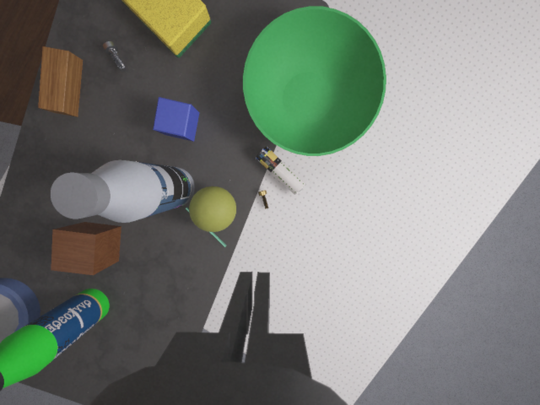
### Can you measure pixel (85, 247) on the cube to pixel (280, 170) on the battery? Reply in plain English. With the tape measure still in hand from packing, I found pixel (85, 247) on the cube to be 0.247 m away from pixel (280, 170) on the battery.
The straight-line distance between pixel (85, 247) on the cube and pixel (280, 170) on the battery is 0.247 m.

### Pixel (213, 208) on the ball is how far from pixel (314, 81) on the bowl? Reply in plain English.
The direct distance between pixel (314, 81) on the bowl and pixel (213, 208) on the ball works out to 0.206 m.

